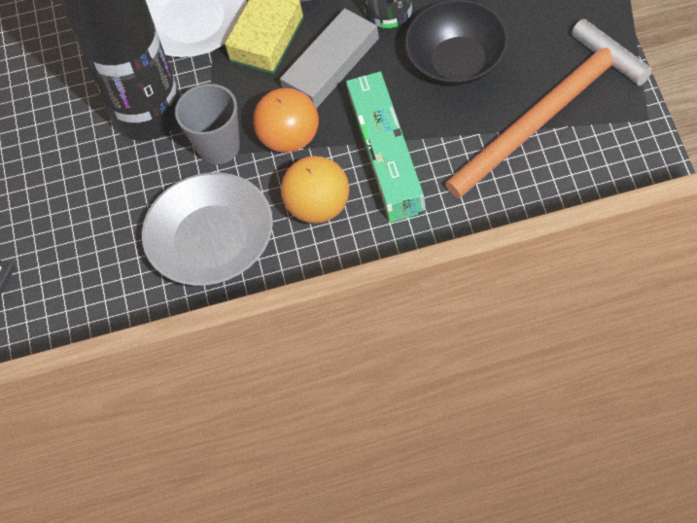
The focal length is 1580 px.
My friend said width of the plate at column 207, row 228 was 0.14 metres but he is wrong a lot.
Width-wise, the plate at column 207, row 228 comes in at 0.15 metres.
